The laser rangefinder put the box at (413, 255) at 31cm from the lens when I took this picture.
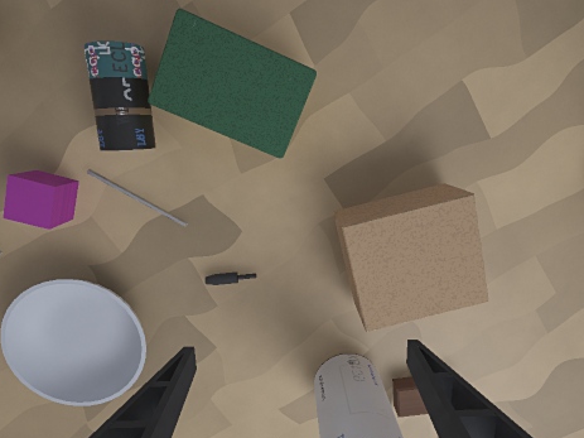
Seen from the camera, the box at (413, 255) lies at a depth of 31cm.
